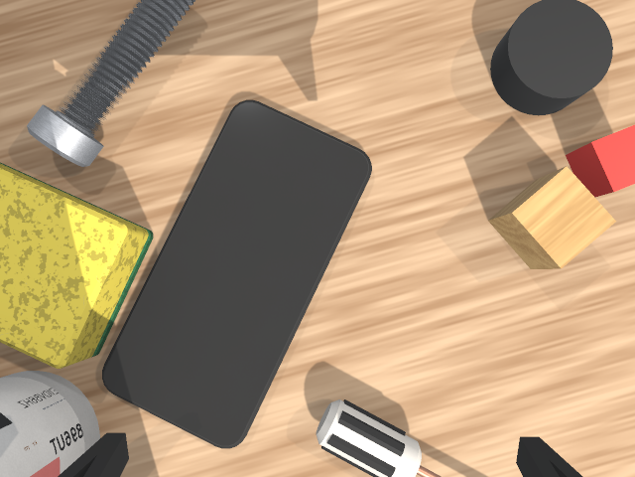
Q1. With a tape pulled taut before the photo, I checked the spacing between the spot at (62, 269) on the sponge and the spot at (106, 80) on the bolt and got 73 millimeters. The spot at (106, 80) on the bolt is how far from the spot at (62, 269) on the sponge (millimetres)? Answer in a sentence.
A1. The direct distance between the spot at (62, 269) on the sponge and the spot at (106, 80) on the bolt works out to 73 millimeters.

